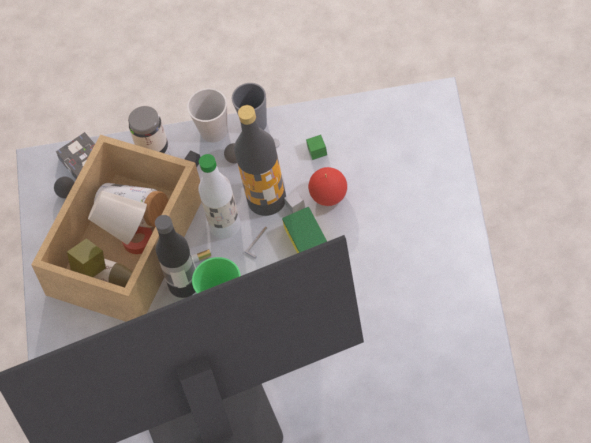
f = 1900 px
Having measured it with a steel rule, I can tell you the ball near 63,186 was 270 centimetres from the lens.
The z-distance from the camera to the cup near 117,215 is 256 centimetres.
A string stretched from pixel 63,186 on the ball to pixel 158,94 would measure 97 centimetres.
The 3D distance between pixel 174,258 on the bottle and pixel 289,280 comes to 31 centimetres.
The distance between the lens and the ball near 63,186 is 270 centimetres.
